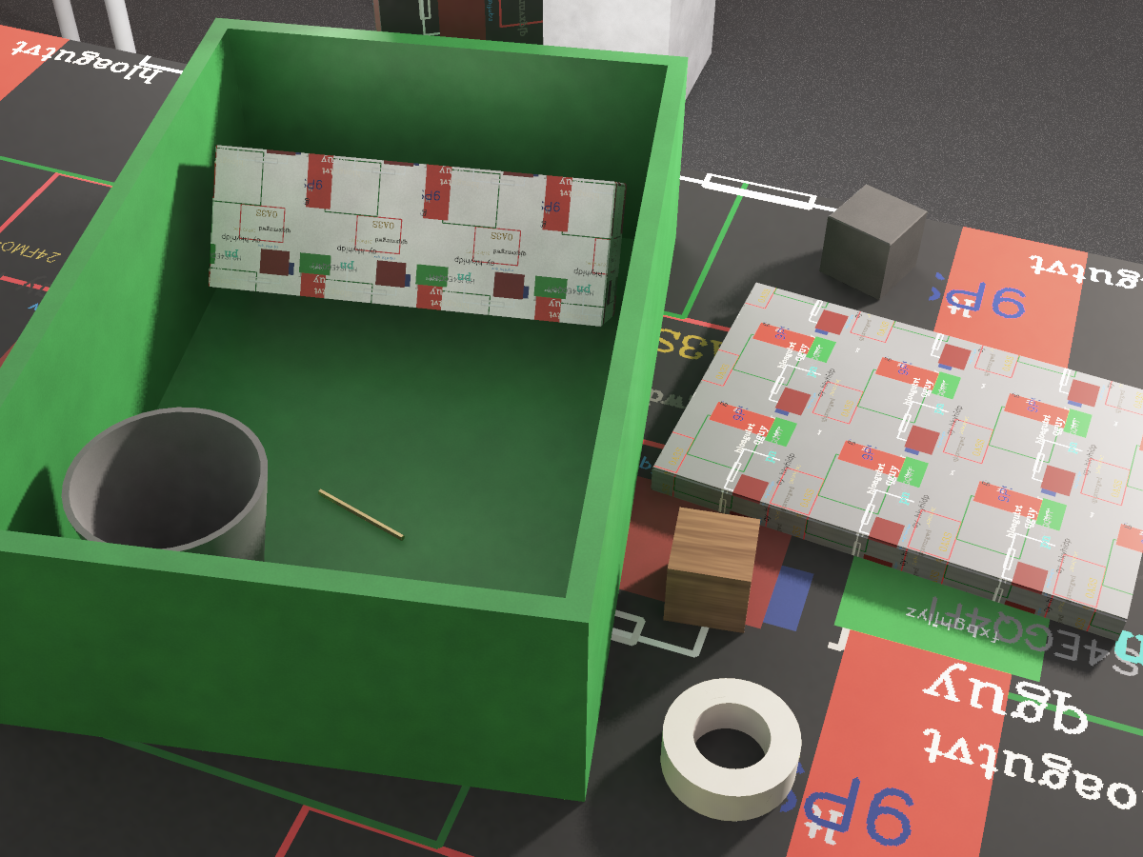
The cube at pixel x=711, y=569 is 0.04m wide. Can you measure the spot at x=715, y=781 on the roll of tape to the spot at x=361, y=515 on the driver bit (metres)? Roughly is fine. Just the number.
0.24

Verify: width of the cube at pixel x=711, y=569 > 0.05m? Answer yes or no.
no

